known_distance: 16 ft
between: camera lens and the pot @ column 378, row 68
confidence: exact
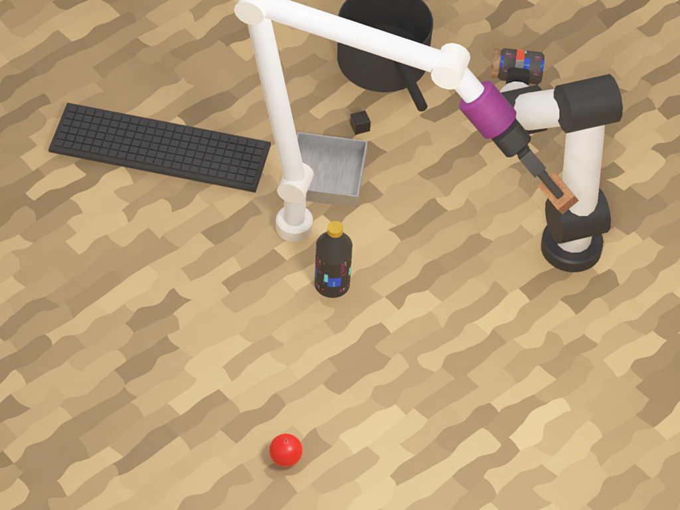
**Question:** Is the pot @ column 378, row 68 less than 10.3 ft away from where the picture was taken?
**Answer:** no

